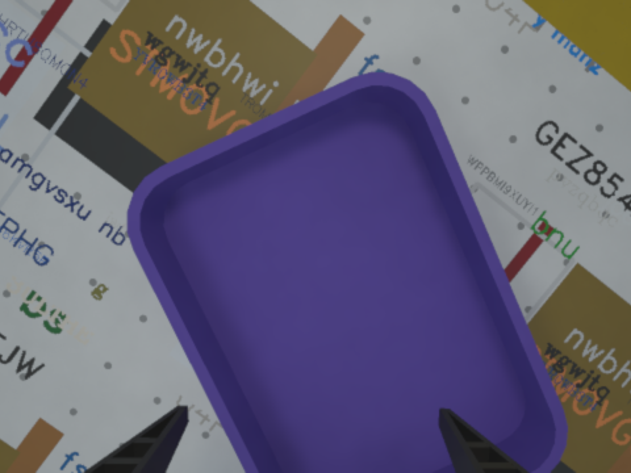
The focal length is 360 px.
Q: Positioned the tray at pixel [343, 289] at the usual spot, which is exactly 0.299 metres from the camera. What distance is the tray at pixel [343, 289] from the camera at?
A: 0.299 metres
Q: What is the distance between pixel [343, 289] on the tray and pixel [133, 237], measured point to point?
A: around 0.165 metres
